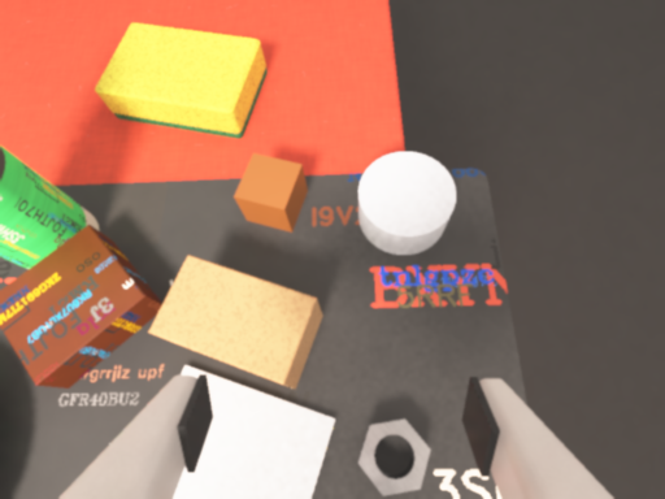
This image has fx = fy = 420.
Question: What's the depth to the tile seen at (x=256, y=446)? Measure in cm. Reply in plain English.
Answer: The depth of the tile seen at (x=256, y=446) is 22.5 centimetres.

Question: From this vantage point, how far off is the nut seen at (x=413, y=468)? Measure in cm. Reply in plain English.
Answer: Measured from the camera, the nut seen at (x=413, y=468) is 20.6 centimetres away.

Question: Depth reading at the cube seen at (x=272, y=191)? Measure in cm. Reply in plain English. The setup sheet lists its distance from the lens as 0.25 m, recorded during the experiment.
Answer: The cube seen at (x=272, y=191) sits 25 centimetres from the camera.

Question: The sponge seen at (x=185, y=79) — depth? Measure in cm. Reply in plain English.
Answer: The camera sees the sponge seen at (x=185, y=79) at a depth of 29.1 centimetres.

